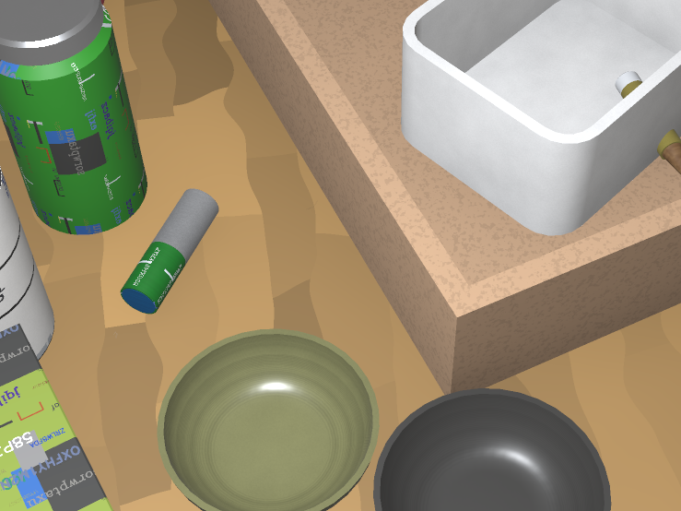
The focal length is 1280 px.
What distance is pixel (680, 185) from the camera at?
697 millimeters.

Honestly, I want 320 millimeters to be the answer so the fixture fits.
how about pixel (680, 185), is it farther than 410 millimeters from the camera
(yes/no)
Yes.

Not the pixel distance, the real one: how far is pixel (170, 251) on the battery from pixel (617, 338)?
232 millimeters.

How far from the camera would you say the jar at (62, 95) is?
601 millimeters.

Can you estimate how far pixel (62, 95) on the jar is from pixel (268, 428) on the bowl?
184 millimeters.

